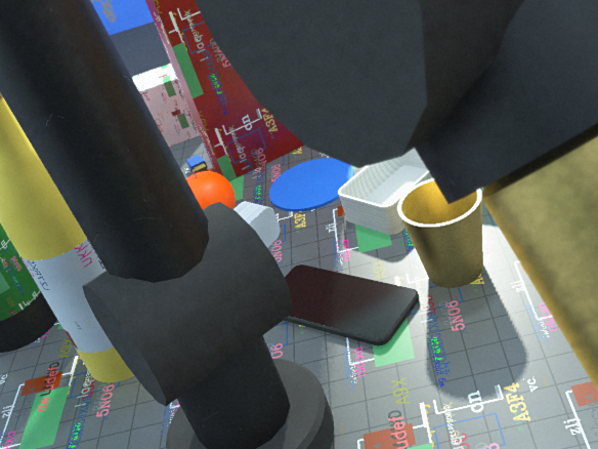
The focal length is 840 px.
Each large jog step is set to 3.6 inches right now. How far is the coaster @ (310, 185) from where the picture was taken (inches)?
~38.5 inches.
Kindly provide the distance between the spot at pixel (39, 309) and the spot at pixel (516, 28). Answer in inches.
~31 inches.
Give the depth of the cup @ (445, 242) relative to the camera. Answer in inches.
~28.6 inches.
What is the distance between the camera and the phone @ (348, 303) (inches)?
~30.7 inches.
